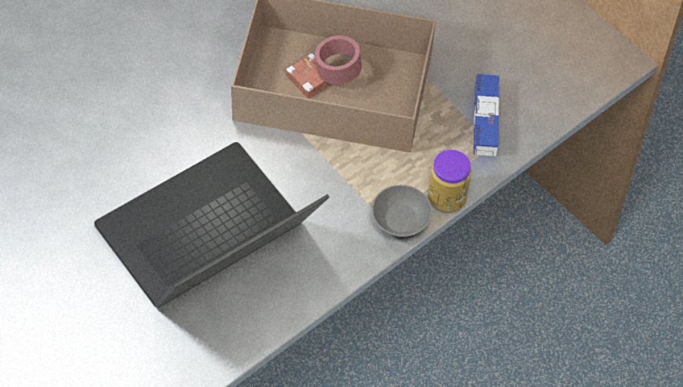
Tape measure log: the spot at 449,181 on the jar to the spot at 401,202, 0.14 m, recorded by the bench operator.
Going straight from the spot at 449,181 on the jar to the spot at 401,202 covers 0.14 m.
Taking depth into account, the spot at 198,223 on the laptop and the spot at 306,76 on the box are 0.41 m apart.
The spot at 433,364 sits 4.15 m from the camera.
